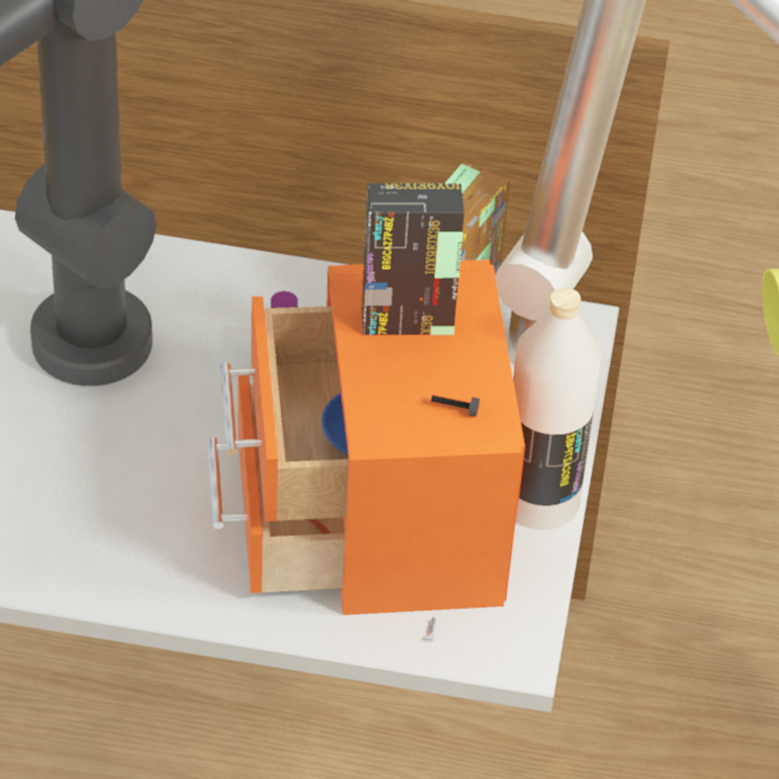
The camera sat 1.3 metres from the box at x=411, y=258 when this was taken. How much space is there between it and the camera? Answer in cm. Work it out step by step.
Depth ≈ 130.0 cm, as given
No estimate is needed, so the answer is 130.0 cm.
